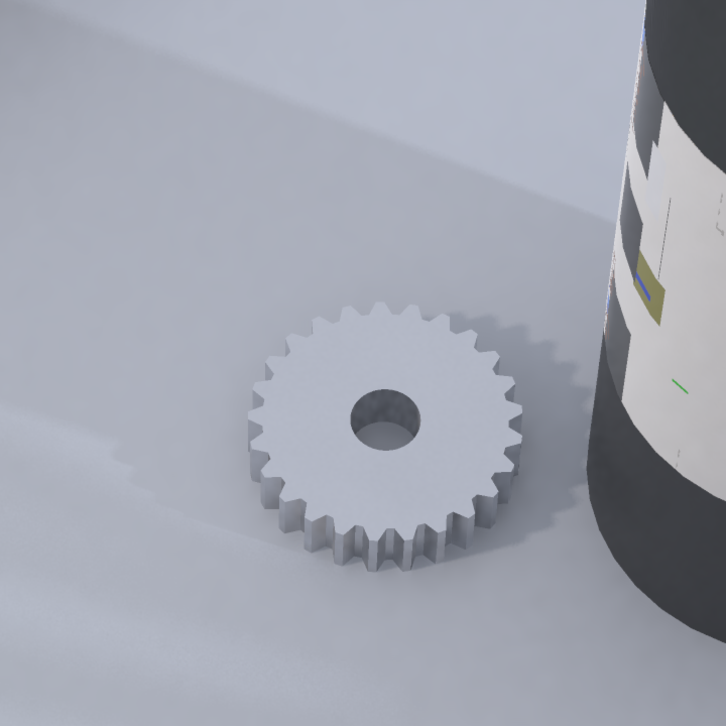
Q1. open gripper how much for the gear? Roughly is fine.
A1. 4 cm

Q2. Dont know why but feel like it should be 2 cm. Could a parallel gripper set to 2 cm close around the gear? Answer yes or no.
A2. no

